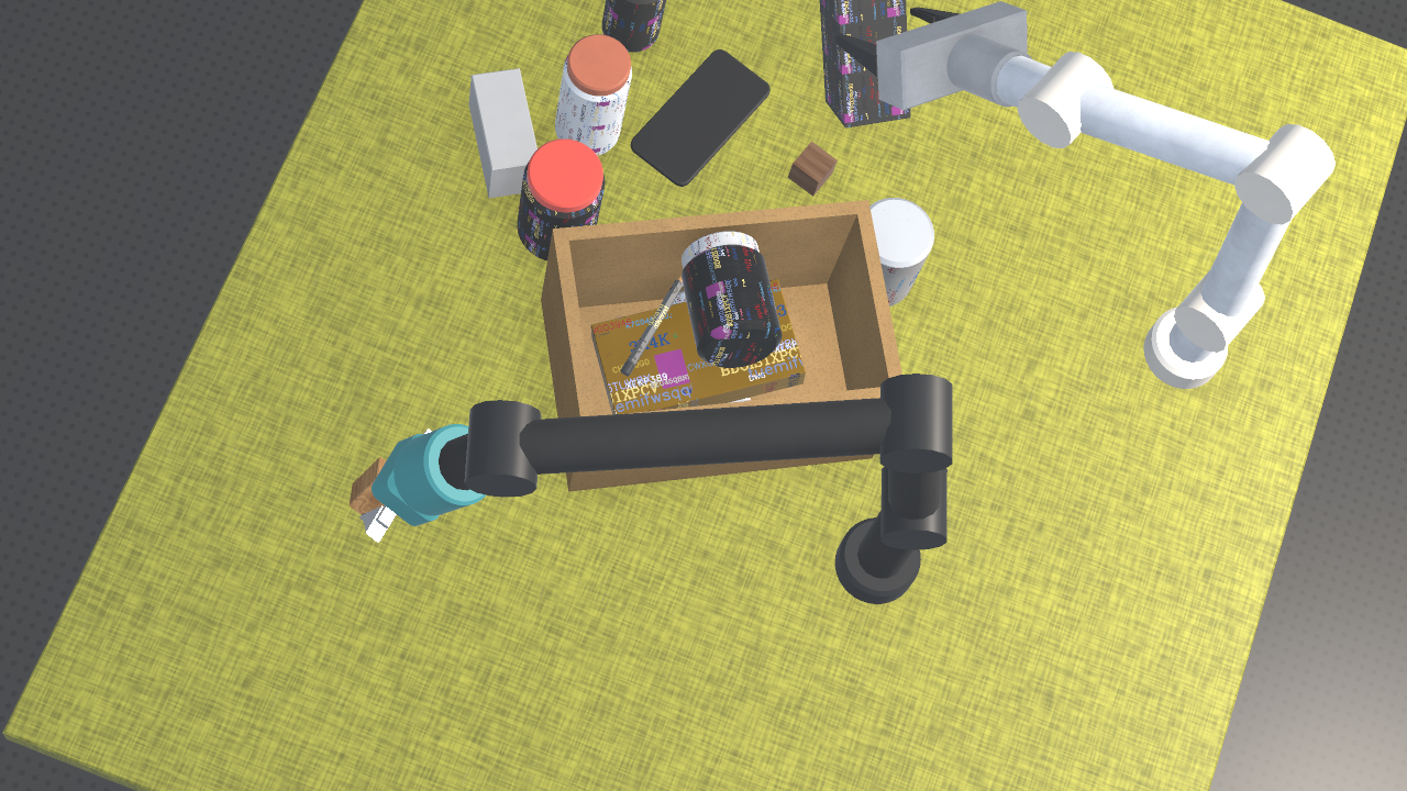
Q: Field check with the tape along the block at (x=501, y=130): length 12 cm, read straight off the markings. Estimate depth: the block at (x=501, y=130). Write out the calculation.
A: Physical span = 12.0 cm (given)
Opposite edges: (491, 73), (517, 193)
Span in pixels = sqrt((517 - 491)^2 + (193 - 73)^2) = 123 px
Focal length: about 2500 px
Distance = focal length * physical span / span in pixels = 2500 * 12.0 / 123 = 243.9 cm
